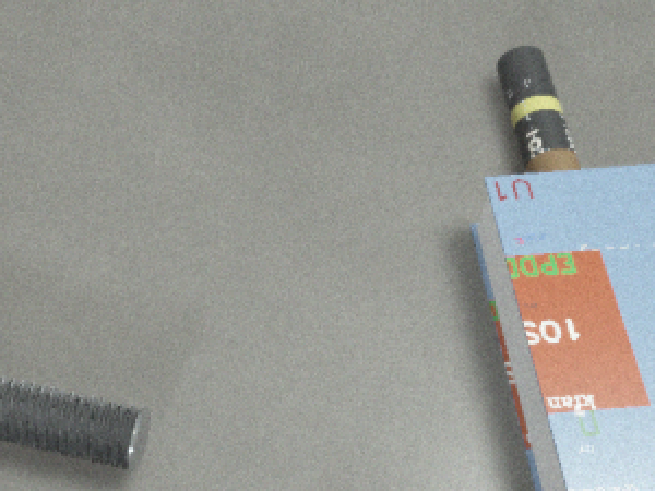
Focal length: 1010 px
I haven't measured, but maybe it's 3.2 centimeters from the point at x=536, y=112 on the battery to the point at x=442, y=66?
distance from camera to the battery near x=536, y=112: 30 centimeters
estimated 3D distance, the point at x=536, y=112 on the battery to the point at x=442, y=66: 4 centimeters
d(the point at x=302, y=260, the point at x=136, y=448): 7.5 centimeters
